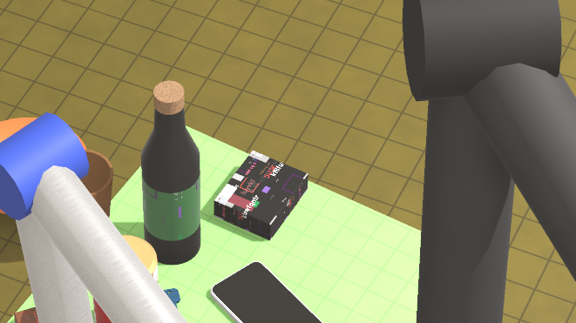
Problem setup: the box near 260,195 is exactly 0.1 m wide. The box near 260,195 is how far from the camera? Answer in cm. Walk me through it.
Real size = 10.0 cm (as stated)
Edges: (234, 175), (288, 214)
Size in the image = √((288 − 234)² + (214 − 175)²) = 67 px
Focal length ≈ 2020 px
Distance = focal length × real size ÷ size in the image = 2020 × 10.0 ÷ 67 = 301.5 cm
